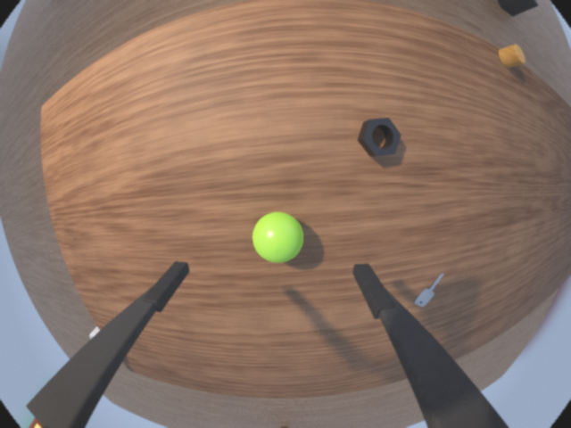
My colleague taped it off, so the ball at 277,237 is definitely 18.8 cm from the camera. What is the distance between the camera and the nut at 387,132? 19.6 cm
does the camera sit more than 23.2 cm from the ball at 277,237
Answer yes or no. no
